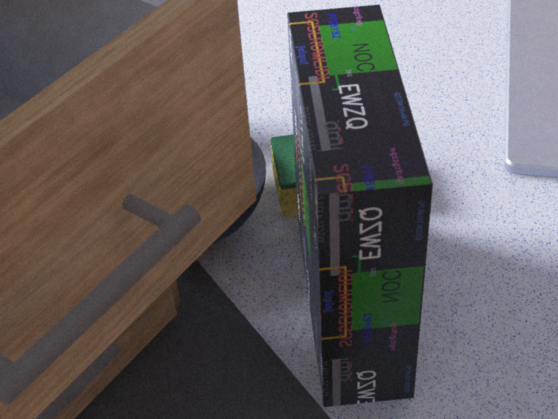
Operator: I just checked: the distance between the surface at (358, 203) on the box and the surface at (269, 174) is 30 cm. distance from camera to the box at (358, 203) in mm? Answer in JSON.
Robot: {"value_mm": 490}
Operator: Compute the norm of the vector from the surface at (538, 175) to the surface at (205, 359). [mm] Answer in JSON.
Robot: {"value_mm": 315}
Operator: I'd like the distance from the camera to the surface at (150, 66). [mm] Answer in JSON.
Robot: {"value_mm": 396}
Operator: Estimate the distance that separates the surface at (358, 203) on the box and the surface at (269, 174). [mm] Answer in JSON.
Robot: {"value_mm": 300}
